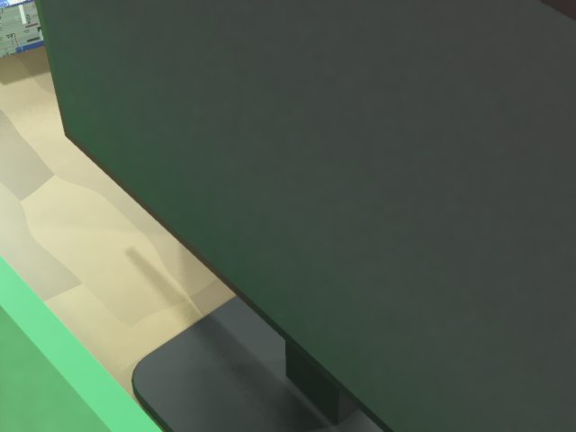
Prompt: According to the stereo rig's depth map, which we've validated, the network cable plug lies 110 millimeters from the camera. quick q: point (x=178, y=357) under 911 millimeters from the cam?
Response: yep

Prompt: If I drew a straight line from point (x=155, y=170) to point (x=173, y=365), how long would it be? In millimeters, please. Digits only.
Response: 145

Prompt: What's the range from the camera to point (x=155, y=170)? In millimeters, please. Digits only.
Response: 716

